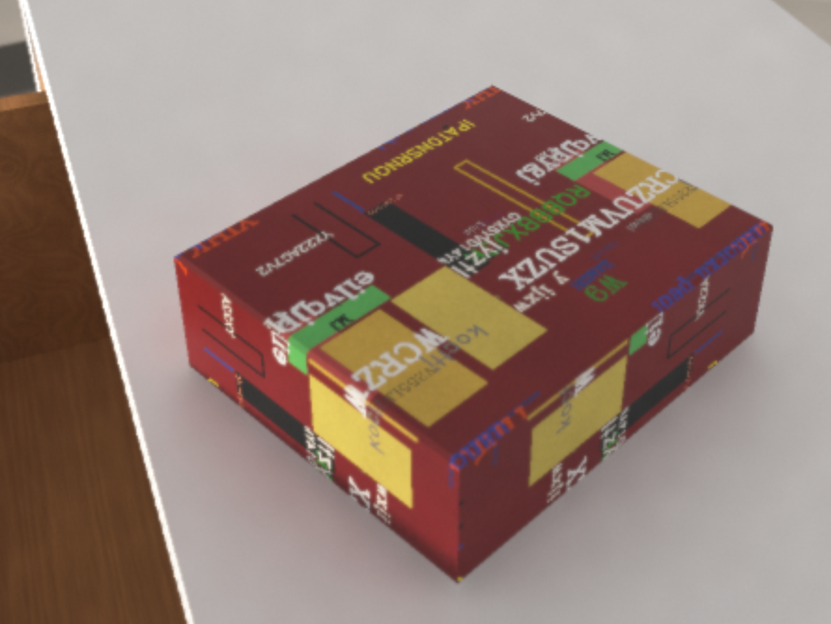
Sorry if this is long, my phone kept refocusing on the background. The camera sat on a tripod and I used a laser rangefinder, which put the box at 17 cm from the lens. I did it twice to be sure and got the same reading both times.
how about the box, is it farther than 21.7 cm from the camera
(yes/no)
No
